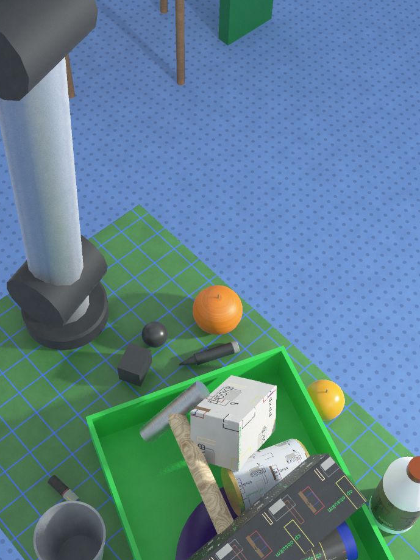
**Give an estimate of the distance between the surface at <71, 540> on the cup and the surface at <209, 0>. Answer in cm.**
242.1

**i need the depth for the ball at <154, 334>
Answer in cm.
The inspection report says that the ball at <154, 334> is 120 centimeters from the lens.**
120

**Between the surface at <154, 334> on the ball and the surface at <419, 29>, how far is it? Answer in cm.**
215.3

